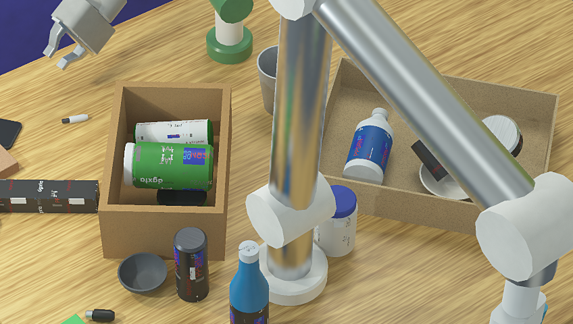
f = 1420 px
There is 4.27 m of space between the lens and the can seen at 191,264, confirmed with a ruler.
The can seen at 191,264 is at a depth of 4.27 m.
